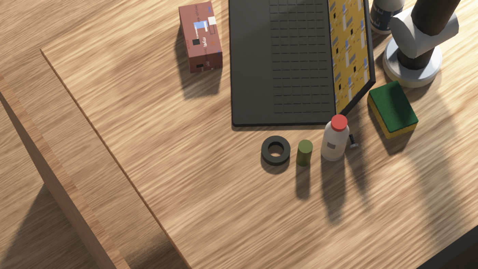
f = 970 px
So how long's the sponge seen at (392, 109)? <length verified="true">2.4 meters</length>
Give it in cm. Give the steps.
2.4 meters can't be right, so I'll go by the picture.
Depth ≈ 192.2 cm
Edges: (380, 86), (404, 133)
Apparent size = √((404 − 380)² + (133 − 86)²) = 53 px
Actual size = depth × apparent size ÷ focal length = 192.2 × 53 ÷ 970 = 10.5 cm
